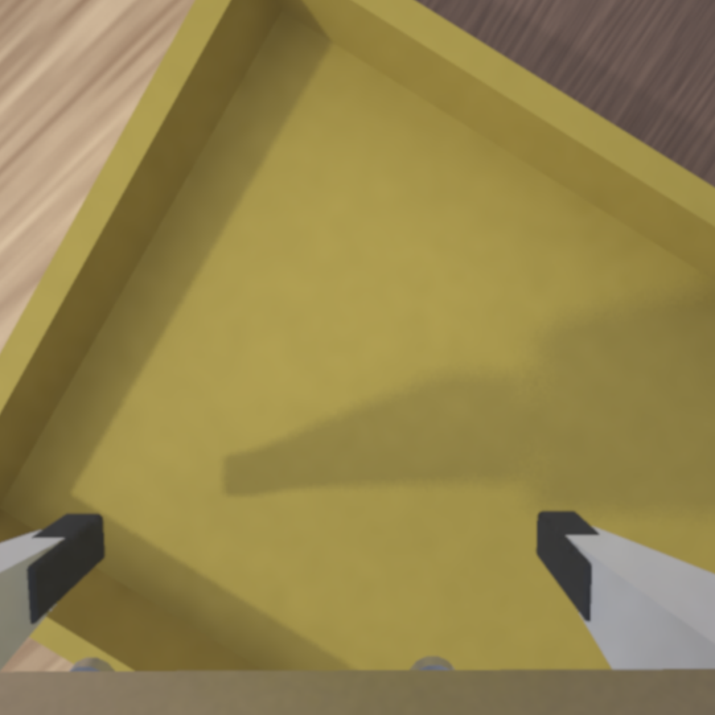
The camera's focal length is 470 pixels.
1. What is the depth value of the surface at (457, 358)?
13.5 cm
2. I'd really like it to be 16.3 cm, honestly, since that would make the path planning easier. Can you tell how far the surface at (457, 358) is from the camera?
13.5 cm
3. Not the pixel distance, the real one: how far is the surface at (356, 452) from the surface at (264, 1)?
12.4 cm
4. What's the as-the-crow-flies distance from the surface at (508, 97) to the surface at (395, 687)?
11.6 cm
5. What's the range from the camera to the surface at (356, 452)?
13.9 cm
